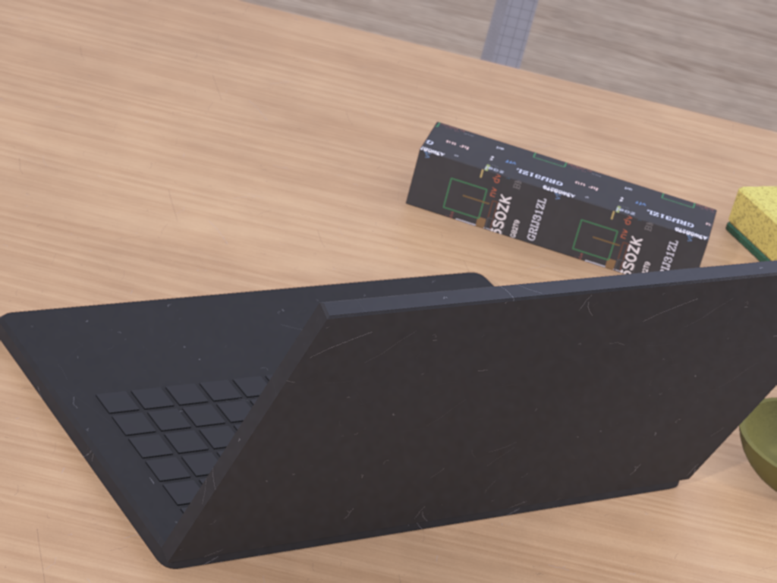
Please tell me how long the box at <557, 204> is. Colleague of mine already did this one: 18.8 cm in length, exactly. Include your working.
True size = 18.8 cm (from the question)
No estimate is needed, so the answer is 18.8 cm.
